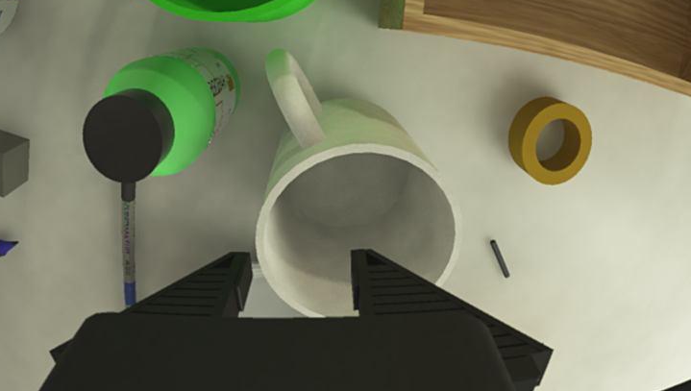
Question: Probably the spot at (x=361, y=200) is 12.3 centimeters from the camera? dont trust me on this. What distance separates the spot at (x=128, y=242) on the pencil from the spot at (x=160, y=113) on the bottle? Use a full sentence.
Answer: Going straight from the spot at (x=128, y=242) on the pencil to the spot at (x=160, y=113) on the bottle covers 14.4 centimeters.

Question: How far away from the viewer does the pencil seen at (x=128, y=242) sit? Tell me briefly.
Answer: The pencil seen at (x=128, y=242) sits 23.3 centimeters from the camera.

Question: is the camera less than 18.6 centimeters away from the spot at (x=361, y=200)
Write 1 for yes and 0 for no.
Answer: 0

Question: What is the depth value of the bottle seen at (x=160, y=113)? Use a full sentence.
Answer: The distance from the camera to the bottle seen at (x=160, y=113) is 12.3 centimeters.

